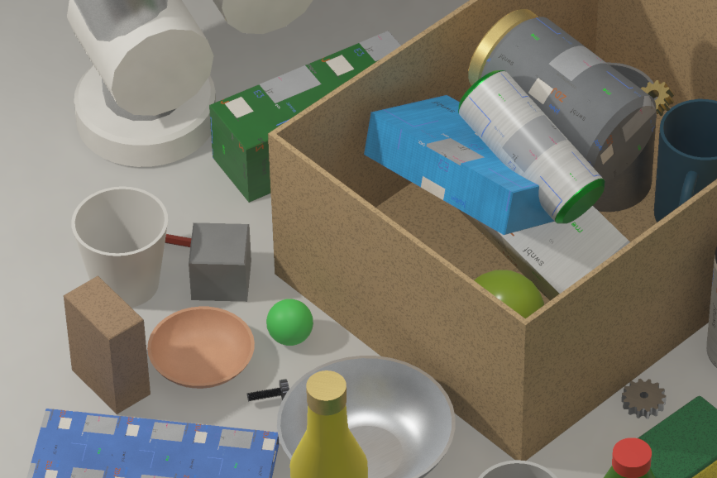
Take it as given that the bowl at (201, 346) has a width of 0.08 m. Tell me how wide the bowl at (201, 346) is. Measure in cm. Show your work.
Actual size ≈ 8.0 cm (as stated)
No estimate is needed, so the answer is 8.0 cm.
